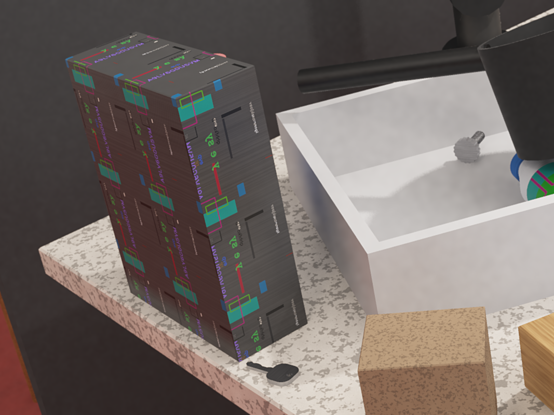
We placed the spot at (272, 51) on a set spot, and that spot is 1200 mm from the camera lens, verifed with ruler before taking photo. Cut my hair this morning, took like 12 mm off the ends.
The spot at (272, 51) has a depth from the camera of 1200 mm.
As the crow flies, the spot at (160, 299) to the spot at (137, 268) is 30 mm.
